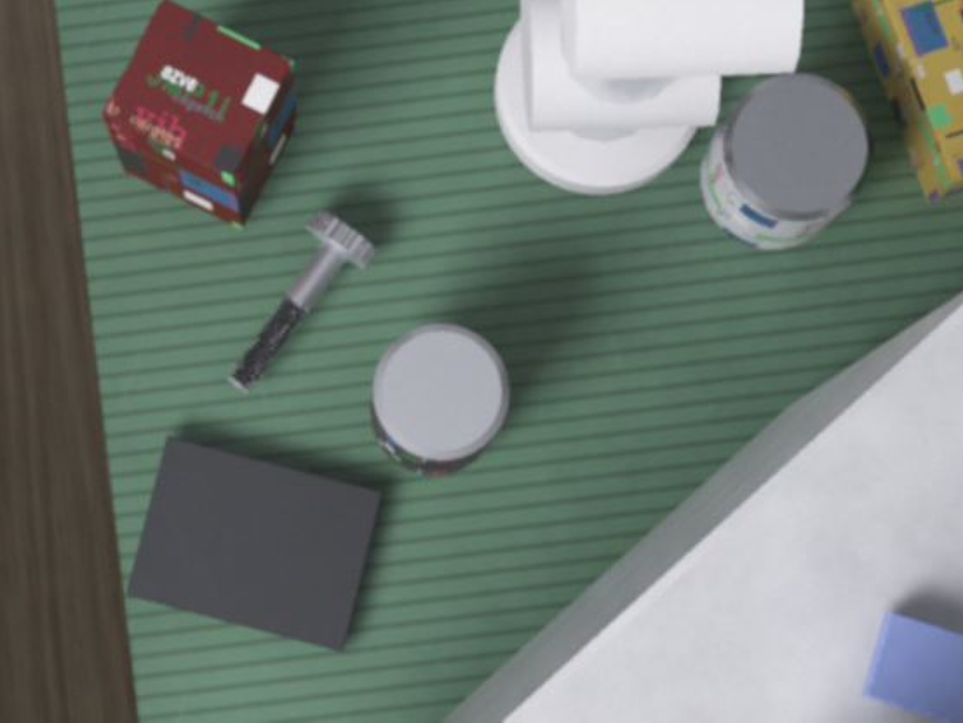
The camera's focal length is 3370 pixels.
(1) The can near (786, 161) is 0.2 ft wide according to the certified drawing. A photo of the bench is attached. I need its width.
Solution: 0.2 ft
